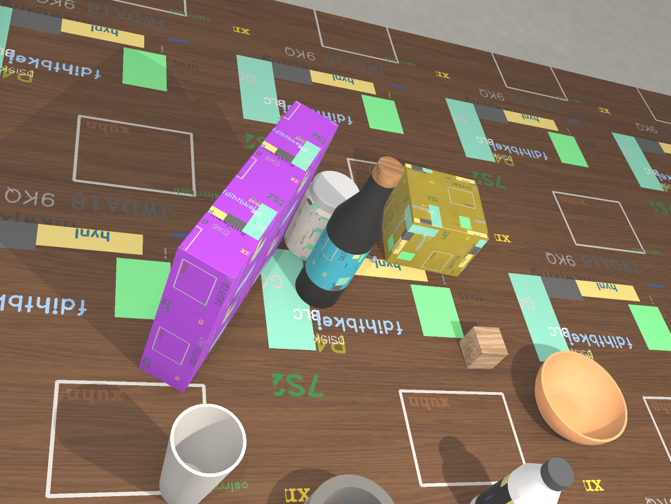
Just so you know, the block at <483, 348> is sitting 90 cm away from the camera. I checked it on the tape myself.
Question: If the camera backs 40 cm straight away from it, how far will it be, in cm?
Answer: 130 cm

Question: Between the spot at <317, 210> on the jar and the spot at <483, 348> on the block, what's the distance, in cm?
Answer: approximately 27.3 cm

